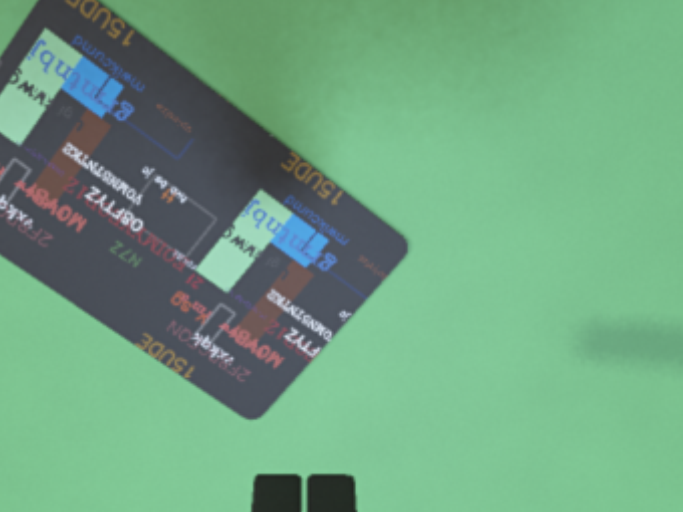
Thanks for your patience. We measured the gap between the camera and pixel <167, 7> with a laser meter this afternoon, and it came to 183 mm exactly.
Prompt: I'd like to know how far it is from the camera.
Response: 183 mm

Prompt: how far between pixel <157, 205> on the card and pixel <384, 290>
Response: 50 mm

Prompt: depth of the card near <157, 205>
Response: 196 mm

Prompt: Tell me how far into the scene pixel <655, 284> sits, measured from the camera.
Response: 208 mm

